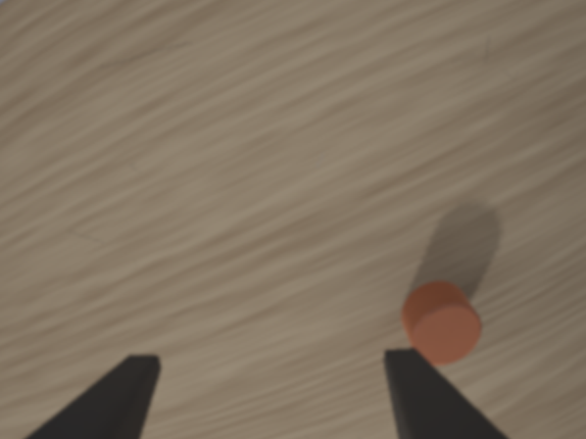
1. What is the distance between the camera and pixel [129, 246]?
Its depth is about 19.8 cm.
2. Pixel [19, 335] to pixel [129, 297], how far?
That's roughly 6.5 cm.
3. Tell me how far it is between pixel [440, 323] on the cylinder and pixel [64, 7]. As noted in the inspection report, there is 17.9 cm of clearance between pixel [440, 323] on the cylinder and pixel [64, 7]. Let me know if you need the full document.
The stated value is 17.9 cm.
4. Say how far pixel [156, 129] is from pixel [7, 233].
It comes to 8 cm.
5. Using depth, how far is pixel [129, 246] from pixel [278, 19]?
I get 10.1 cm.
